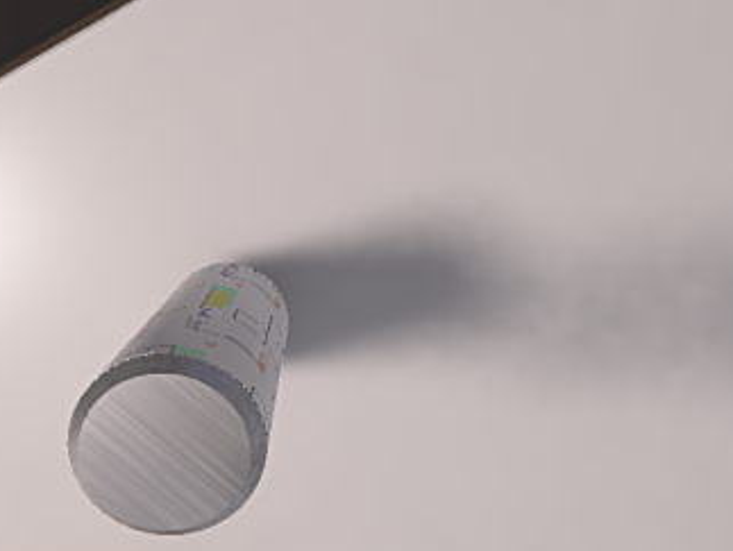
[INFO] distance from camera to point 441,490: 34 centimeters.
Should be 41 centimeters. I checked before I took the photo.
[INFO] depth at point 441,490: 41 centimeters.
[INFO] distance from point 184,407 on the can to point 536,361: 24 centimeters.
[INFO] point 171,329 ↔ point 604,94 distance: 26 centimeters.
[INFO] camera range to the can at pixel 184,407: 22 centimeters.
